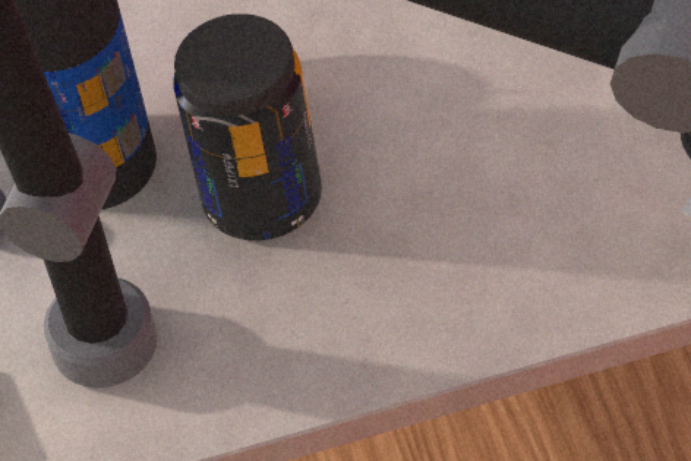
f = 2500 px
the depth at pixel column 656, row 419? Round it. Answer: About 2.7 m
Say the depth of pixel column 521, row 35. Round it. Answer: About 1.2 m
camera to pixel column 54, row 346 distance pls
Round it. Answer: About 1.7 m
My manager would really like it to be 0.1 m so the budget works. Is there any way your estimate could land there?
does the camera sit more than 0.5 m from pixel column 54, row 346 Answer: Yes
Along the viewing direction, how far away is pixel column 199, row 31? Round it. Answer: About 1.7 m
